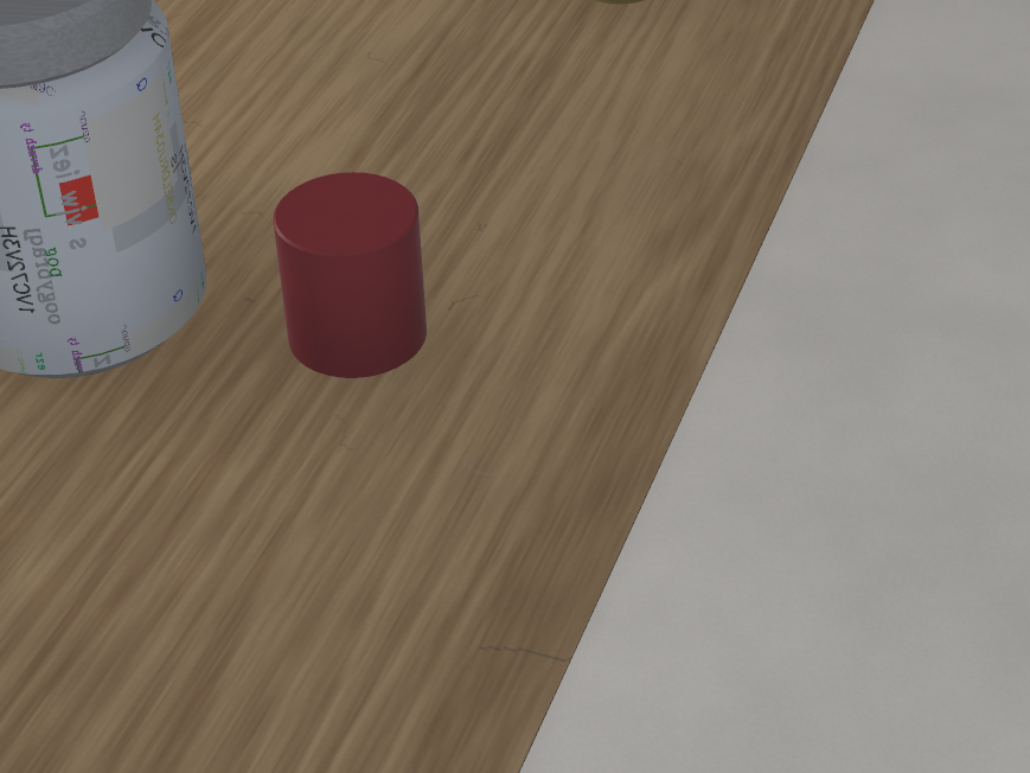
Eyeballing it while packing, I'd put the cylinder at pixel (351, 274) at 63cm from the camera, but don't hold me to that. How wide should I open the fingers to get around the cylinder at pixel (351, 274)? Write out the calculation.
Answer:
Distance ≈ 45.5 cm
Opposite edges: (281, 282), (423, 268)
Apparent size = √((423 - 281)² + (282 - 268)²) = 143 px
Focal length ≈ 1940 px
True size = distance · apparent size / focal length = 45.5 · 143 / 1940 = 3.4 cm
